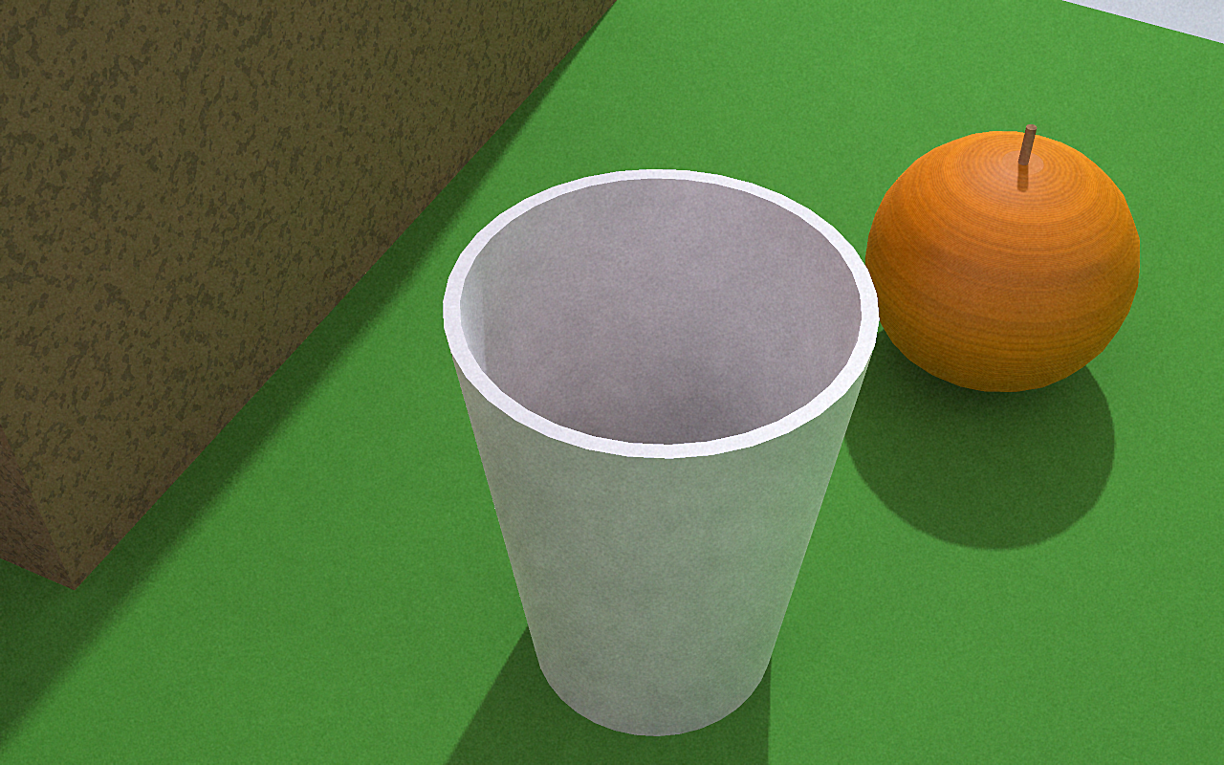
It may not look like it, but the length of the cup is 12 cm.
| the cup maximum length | 12 cm |
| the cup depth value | 33.1 cm |
